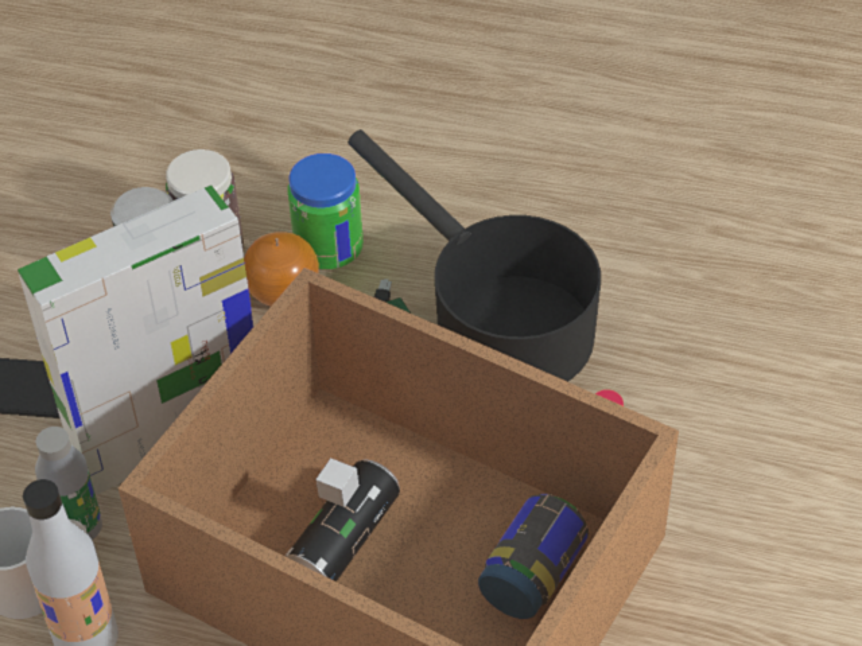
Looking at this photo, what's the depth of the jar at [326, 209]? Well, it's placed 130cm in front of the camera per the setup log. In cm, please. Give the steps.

Distance from the camera ~ 130.0 cm (as stated)
Answer: 130.0 cm
